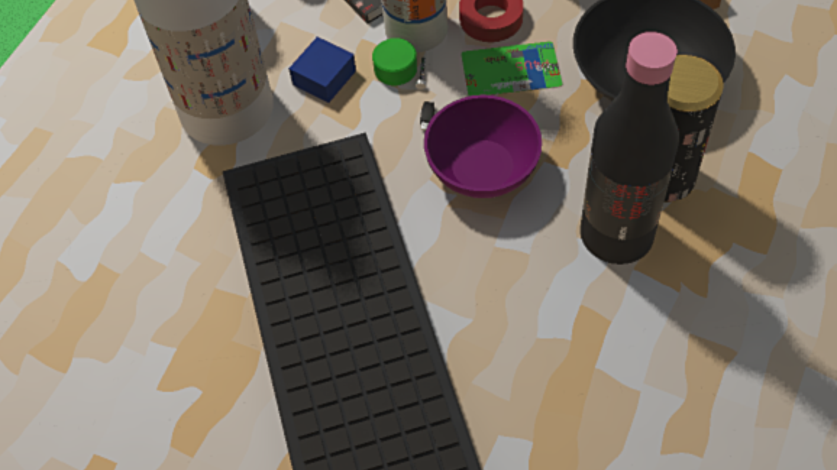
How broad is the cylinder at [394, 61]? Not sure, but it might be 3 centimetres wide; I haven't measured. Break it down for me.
Distance ≈ 98.2 cm
Edge pixels: (372, 61), (416, 61)
Size in the image = 416 - 372 = 44 px
Focal length ≈ 1080 px
Actual size = distance * size in the image / focal length = 98.2 * 44 / 1080 = 4.0 cm
